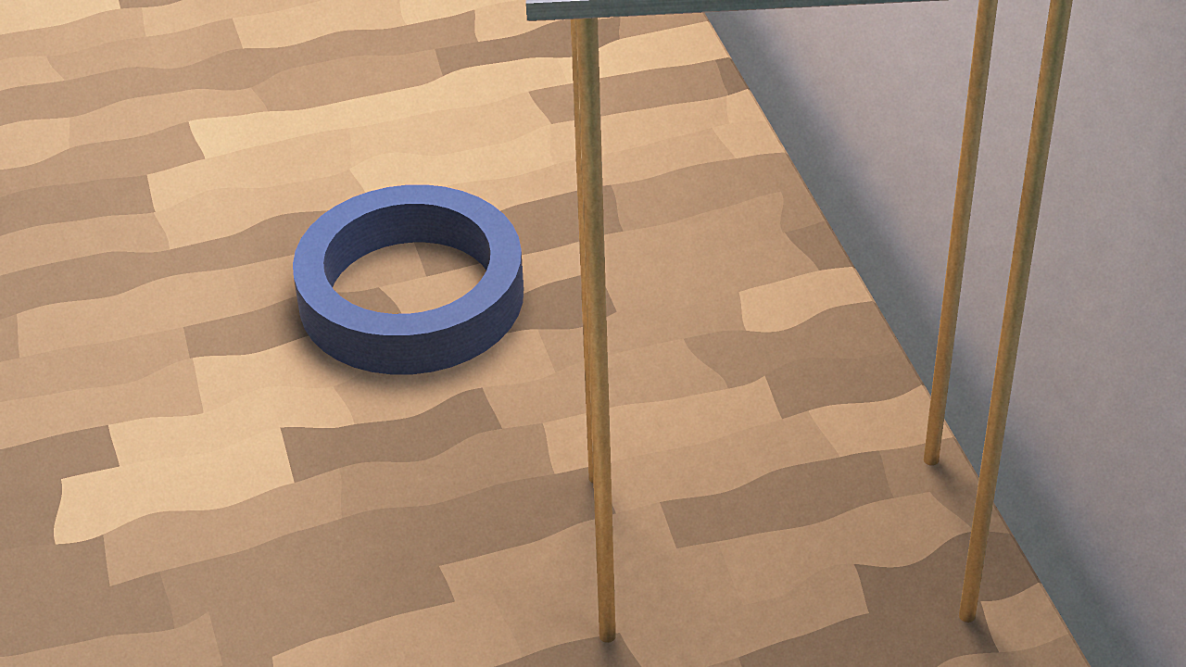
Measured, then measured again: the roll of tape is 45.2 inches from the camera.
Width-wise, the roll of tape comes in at 5 inches.
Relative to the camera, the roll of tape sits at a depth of 45.2 inches.
